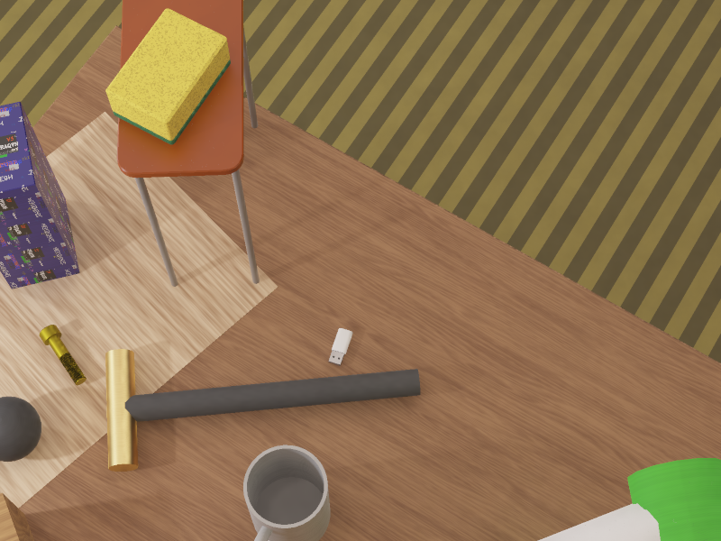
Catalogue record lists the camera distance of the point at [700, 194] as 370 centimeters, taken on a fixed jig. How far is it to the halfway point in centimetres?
185 centimetres
